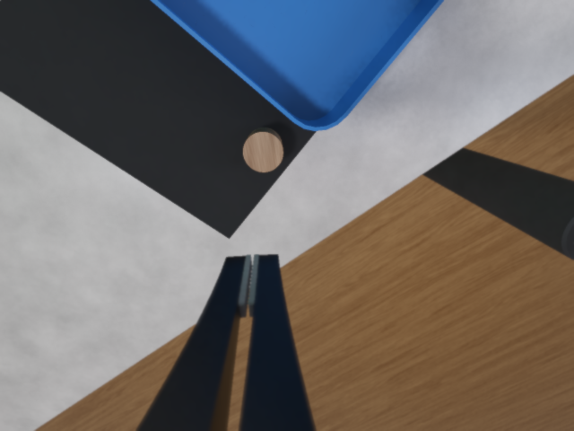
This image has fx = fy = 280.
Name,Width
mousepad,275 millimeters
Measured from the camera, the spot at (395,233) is 1331 millimeters away.
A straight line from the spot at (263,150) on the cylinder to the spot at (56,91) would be 210 millimeters long.
